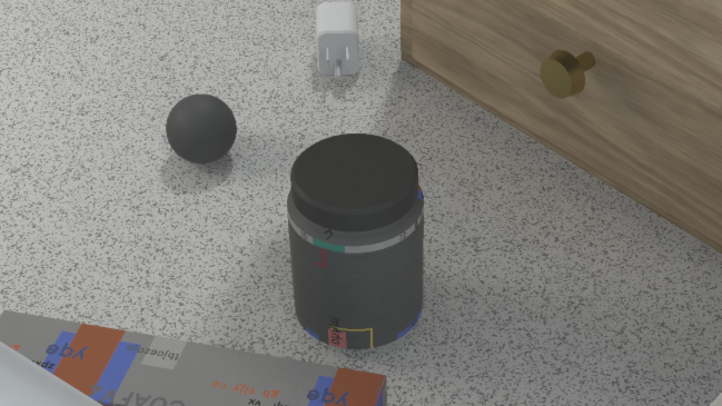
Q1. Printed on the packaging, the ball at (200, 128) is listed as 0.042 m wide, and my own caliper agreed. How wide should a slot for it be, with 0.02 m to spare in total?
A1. 0.062 m.

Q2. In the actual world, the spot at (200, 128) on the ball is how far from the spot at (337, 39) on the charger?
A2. About 0.13 m.

